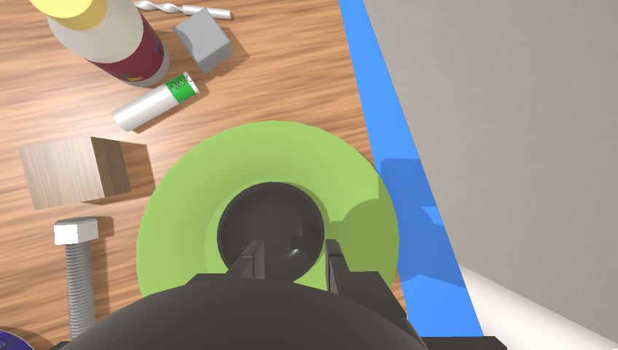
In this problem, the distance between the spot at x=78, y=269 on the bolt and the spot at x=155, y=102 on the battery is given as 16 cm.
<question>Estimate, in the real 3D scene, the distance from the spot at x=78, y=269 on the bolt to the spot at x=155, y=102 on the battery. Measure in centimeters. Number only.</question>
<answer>16</answer>
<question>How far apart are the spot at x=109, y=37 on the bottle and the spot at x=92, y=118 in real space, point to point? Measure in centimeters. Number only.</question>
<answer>10.9</answer>
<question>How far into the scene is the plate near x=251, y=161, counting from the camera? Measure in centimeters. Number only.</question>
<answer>27.6</answer>
